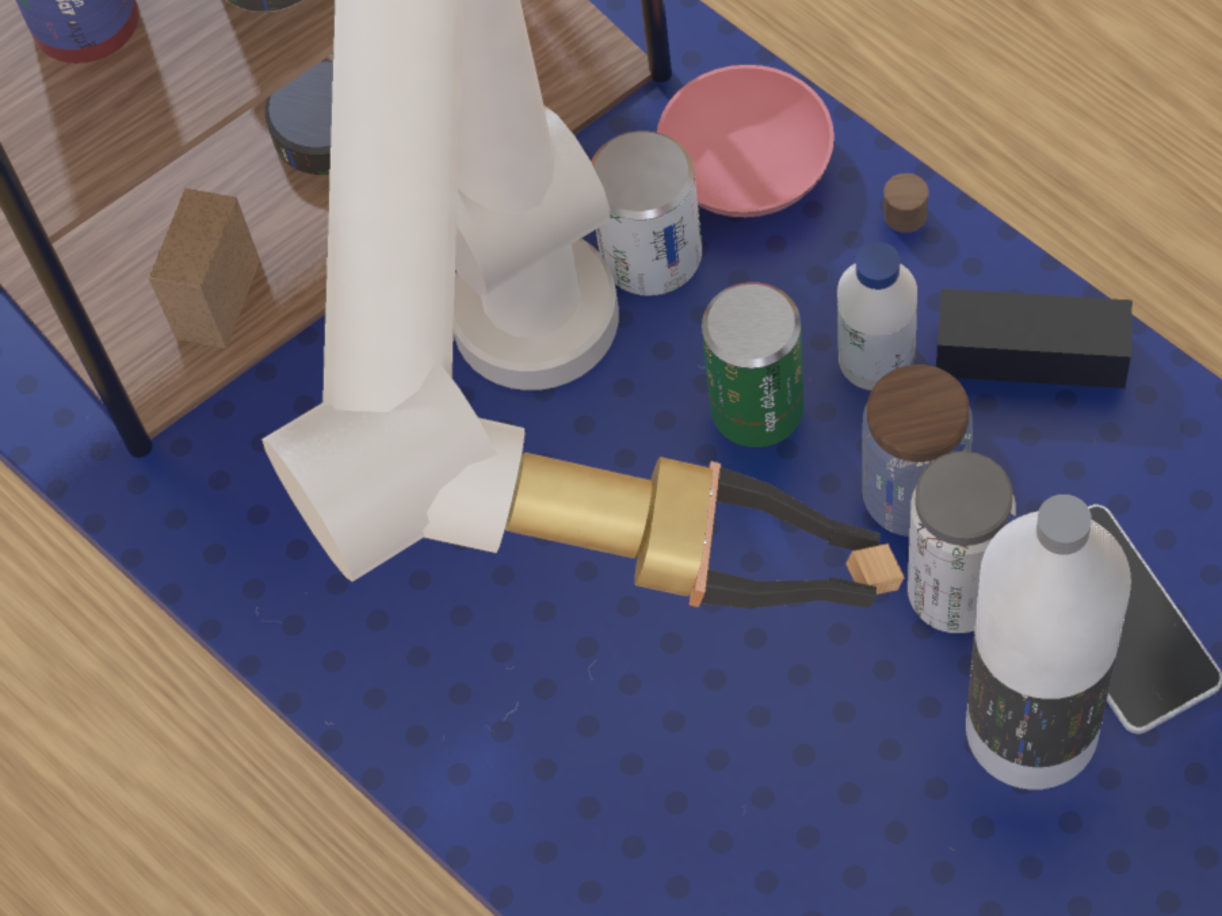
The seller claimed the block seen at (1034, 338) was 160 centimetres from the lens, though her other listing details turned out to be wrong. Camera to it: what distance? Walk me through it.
Physical size ≈ 13.3 cm
Edges: (938, 332), (1130, 344)
Apparent size = √((1130 − 938)² + (344 − 332)²) = 192 px
Focal length ≈ 2620 px
Distance = focal length × physical size / apparent size = 2620 × 13.3 / 192 = 181.5 cm
